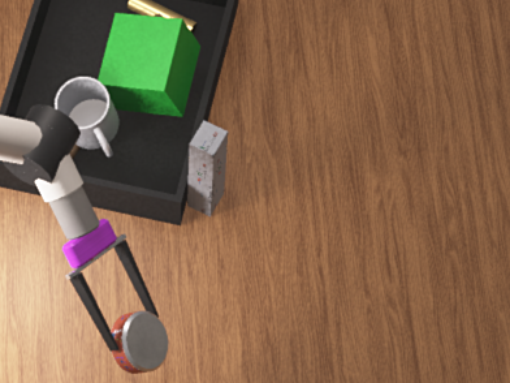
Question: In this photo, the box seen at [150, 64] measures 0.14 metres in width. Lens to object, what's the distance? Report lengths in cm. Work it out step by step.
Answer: True size = 14.0 cm (your figure)
Edges: (105, 53), (193, 75)
Size in pixels = sqrt((193 - 105)^2 + (75 - 53)^2) = 91 px
Focal length ≈ 2010 px
Distance from the camera = focal length * true size / size in pixels = 2010 * 14.0 / 91 = 309.2 cm
